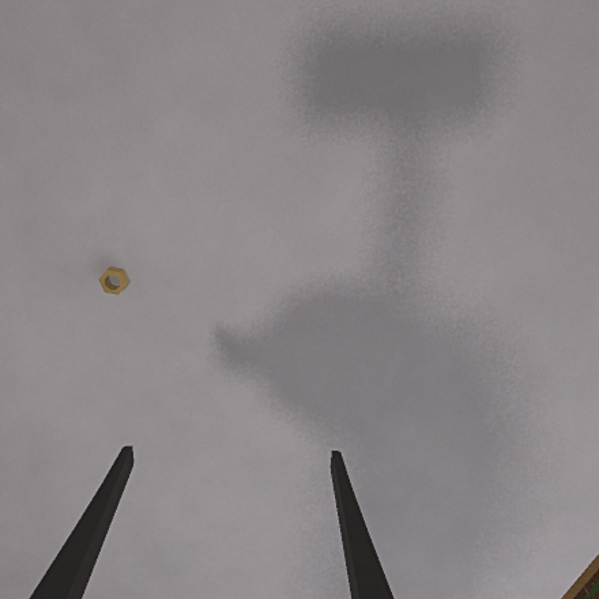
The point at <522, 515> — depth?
33cm
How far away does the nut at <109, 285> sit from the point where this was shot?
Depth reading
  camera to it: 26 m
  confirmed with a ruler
About 26cm, going by the photo. Is 26 m a typo?
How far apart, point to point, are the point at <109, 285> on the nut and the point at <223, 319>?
6.4cm
